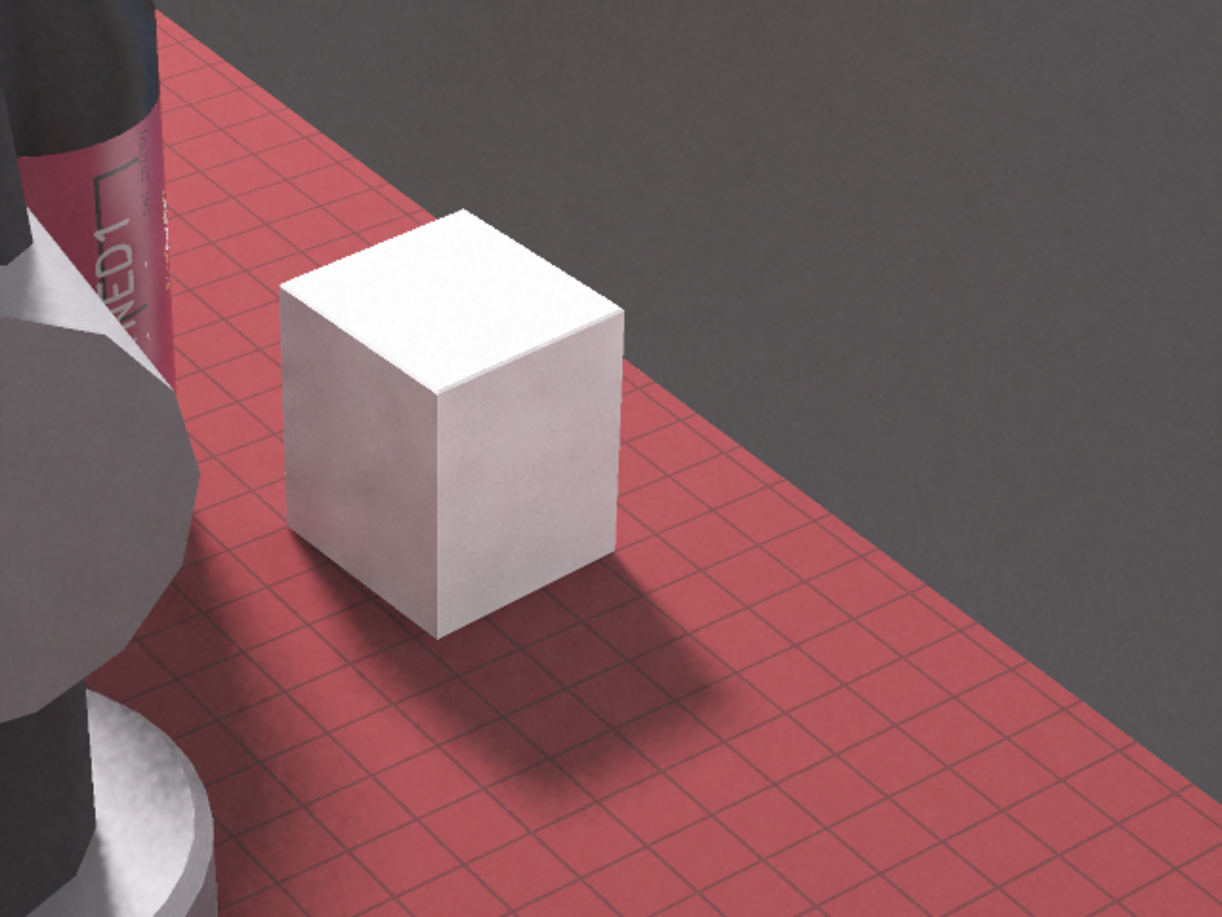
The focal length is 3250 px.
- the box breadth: 8.9 cm
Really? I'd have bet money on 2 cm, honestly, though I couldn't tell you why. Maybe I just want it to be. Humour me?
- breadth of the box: 8.9 cm
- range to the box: 80.9 cm
